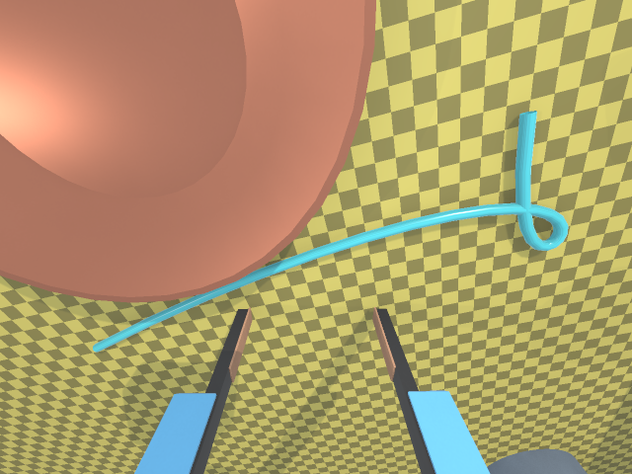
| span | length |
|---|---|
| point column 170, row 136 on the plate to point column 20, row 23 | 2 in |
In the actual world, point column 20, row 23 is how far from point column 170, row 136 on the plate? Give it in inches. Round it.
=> 2 in.
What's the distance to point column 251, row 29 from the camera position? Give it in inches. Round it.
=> ~3 in.
